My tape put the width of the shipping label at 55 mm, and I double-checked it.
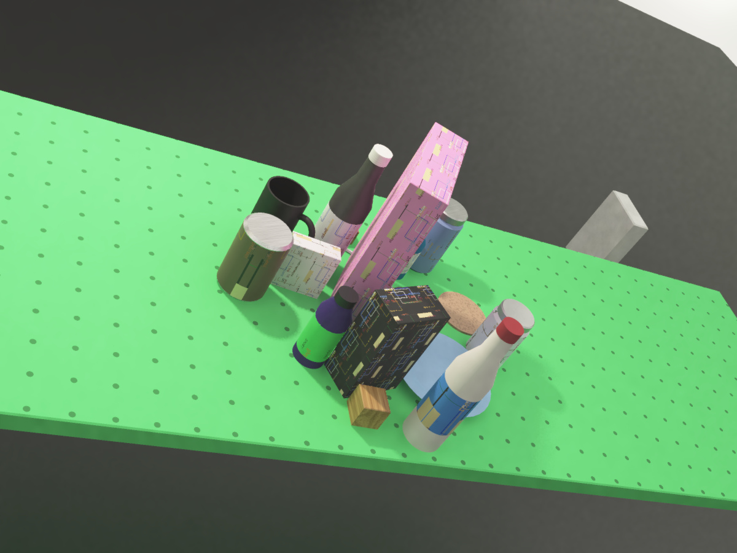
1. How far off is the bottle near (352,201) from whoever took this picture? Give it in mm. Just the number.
1240
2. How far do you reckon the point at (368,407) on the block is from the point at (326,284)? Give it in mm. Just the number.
267
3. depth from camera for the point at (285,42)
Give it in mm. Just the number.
3236
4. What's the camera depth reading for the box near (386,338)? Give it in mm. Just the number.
1095
